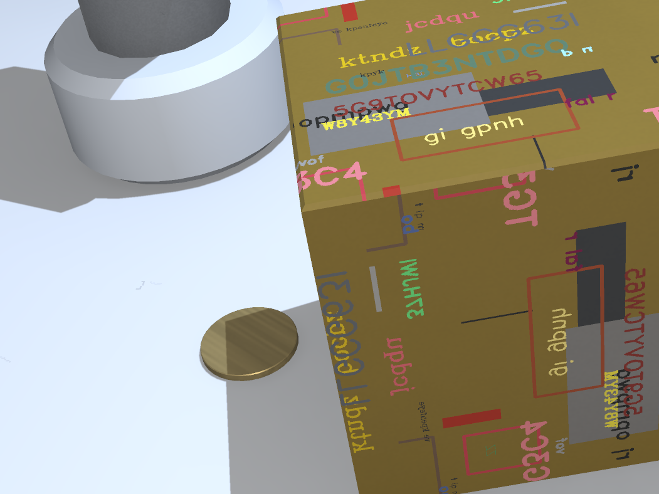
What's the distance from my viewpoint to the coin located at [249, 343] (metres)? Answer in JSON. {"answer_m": 0.276}
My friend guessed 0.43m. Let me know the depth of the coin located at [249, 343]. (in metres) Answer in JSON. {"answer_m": 0.276}
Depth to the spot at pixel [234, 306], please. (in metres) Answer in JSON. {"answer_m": 0.29}
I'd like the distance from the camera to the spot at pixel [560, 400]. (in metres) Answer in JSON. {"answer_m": 0.221}
